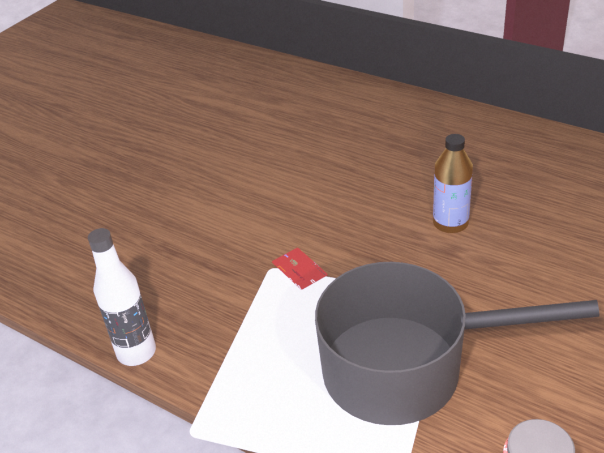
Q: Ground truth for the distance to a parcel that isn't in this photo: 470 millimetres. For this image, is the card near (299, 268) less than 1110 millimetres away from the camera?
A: No
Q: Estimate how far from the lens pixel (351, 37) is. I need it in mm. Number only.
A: 1745
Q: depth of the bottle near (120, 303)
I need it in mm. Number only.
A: 1122
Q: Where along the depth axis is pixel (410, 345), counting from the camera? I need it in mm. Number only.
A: 1187
